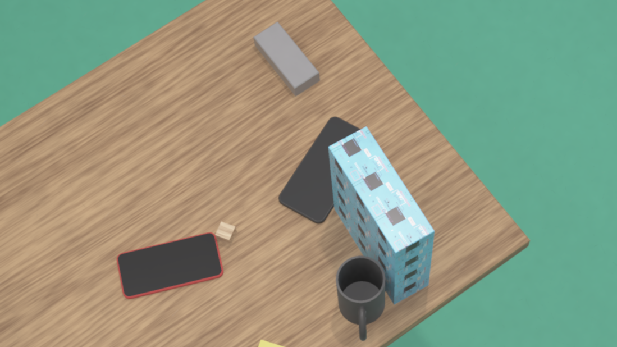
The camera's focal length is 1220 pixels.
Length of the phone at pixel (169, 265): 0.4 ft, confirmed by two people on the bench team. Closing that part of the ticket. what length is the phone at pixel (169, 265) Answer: I'll go with the given 0.4 ft.
